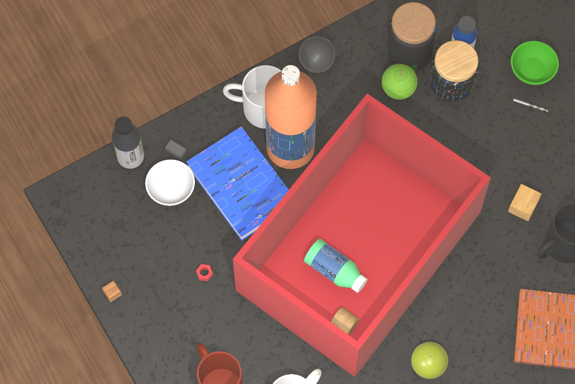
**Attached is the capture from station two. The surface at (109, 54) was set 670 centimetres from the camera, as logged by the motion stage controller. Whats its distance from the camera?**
670 centimetres

